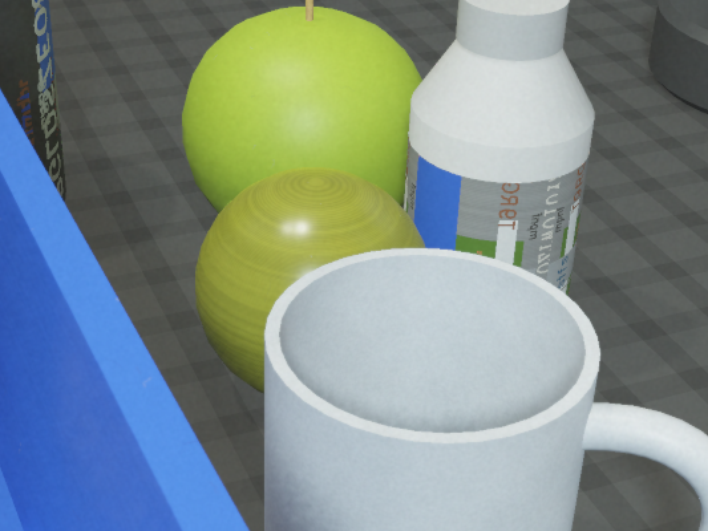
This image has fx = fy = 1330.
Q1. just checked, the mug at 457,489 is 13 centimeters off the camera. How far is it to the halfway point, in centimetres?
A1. 6.5

